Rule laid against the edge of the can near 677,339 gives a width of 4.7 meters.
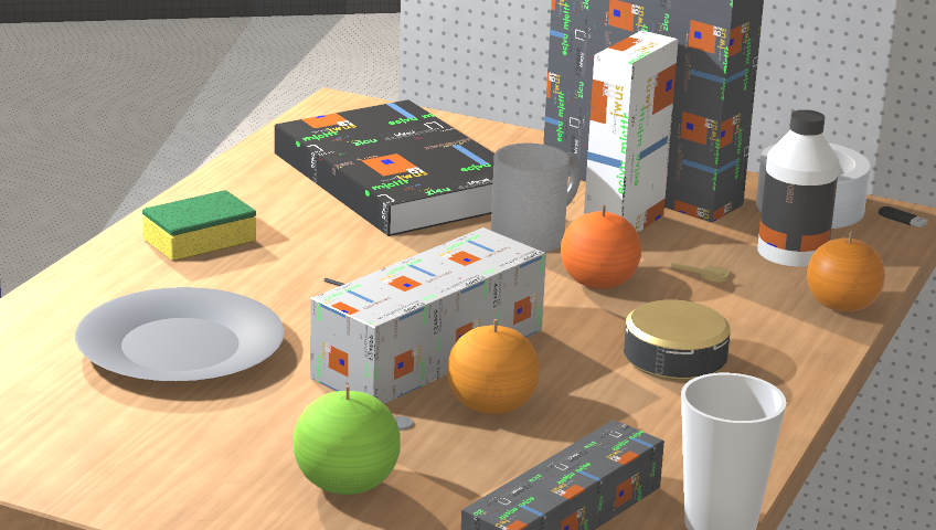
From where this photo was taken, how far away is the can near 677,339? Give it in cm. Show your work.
4.7 meters can't be right, so I'll go by the picture.
Real size ≈ 8.3 cm
Edge pixels: (624, 335), (728, 345)
Size in pixels = √((728 − 624)² + (345 − 335)²) = 104 px
Focal length ≈ 2150 px
Depth = focal length × real size / size in pixels = 2150 × 8.3 / 104 = 171.6 cm
